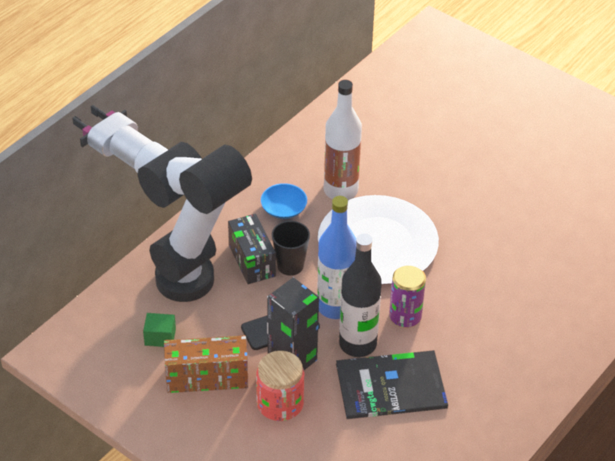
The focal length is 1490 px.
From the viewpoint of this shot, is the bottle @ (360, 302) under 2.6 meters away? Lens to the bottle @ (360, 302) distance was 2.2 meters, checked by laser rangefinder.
yes
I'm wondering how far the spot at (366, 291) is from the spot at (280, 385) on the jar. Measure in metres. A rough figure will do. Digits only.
0.2
